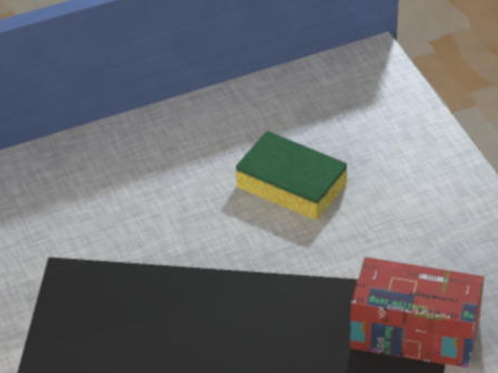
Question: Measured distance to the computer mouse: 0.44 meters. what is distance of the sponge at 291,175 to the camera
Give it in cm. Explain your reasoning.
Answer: True size ≈ 10.9 cm
Opposite edges: (245, 155), (337, 194)
Apparent size = √((337 - 245)² + (194 - 155)²) = 100 px
Focal length ≈ 1740 px
Depth = focal length × true size / apparent size = 1740 × 10.9 / 100 = 189.7 cm
